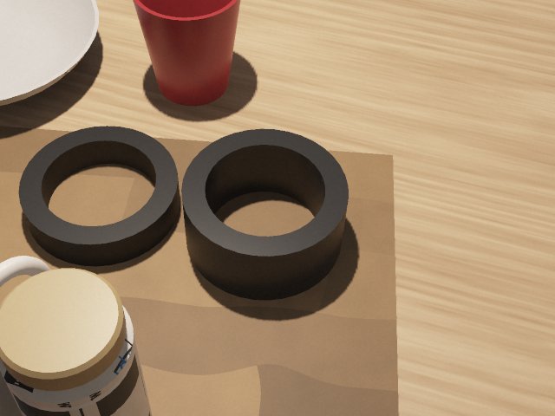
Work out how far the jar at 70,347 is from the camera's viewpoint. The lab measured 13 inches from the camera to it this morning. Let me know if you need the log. The depth is 13 inches.
